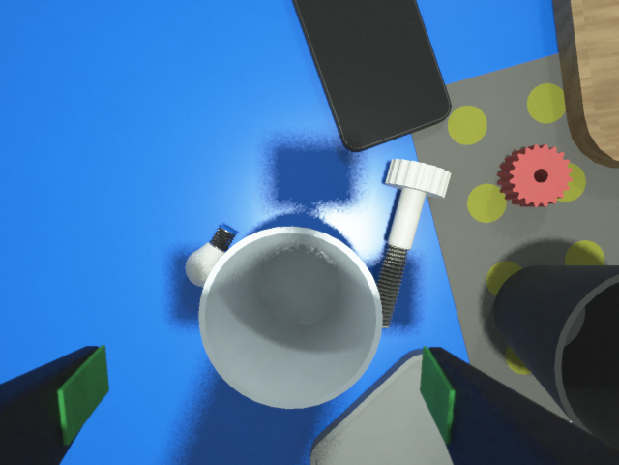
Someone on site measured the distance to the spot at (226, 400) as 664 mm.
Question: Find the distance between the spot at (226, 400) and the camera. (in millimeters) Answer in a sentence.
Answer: That's given as 664 mm.

